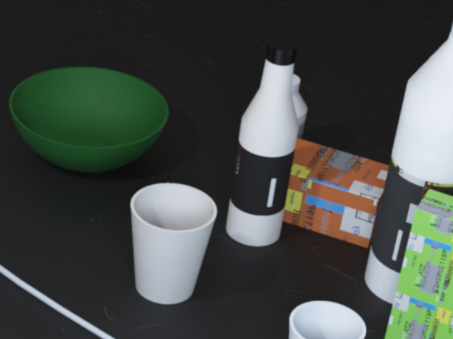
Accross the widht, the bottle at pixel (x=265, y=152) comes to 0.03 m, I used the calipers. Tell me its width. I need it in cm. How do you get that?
True size ≈ 3.0 cm (from the question)
No estimate is needed, so the answer is 3.0 cm.
